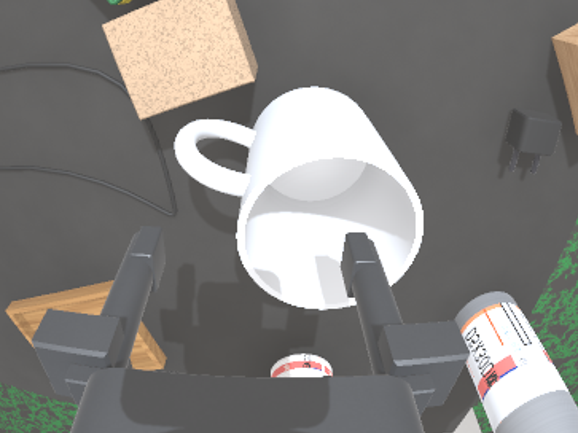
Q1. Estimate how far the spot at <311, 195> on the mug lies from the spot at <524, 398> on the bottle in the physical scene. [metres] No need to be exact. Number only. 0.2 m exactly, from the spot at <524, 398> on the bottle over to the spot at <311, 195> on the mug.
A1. 0.2

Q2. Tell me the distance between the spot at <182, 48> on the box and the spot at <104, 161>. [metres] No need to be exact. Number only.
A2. 0.11

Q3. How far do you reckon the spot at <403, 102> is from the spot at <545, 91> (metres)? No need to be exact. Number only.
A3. 0.1

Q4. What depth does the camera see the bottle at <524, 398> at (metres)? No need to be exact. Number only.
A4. 0.24

